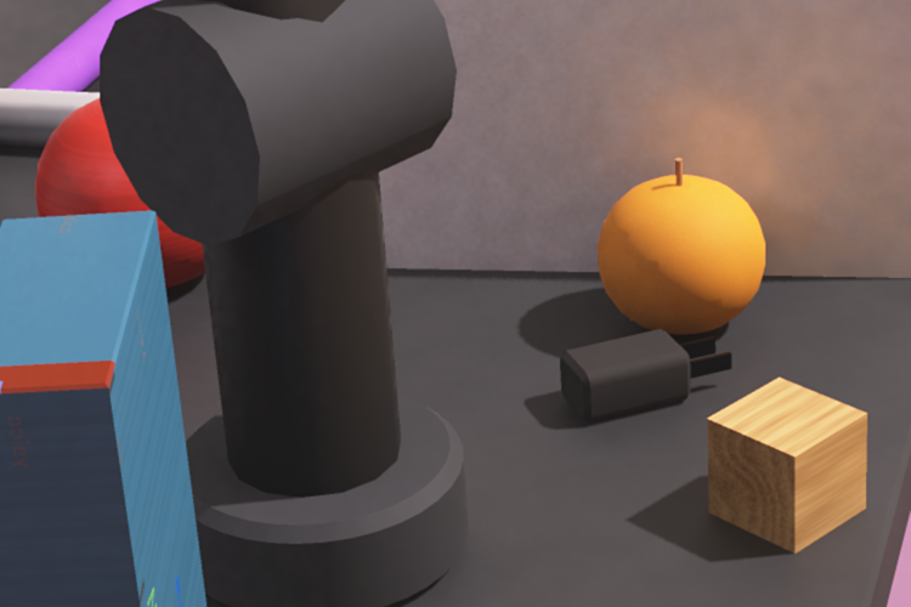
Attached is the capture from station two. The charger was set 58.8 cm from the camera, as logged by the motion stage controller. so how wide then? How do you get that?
Depth = 58.8 cm (given)
Endpoints: (637, 334), (654, 407)
Apparent size = sqrt((654 - 637)^2 + (407 - 334)^2) = 75 px
Focal length: about 2260 px
Actual size = depth * apparent size / focal length = 58.8 * 75 / 2260 = 2.0 cm
